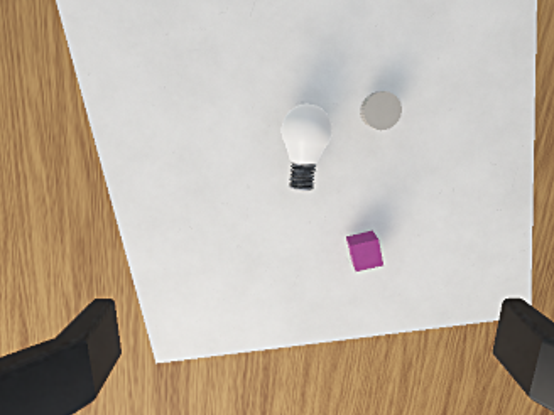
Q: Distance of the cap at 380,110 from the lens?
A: Roughly 15.1 inches.
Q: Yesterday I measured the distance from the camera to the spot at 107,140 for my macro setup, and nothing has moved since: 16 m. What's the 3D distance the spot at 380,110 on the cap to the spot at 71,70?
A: Roughly 11.7 inches.
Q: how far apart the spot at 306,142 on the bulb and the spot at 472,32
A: Roughly 7.3 inches.
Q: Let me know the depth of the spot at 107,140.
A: It looks closer to 16.4 inches, so I'd double-check that 16 m.
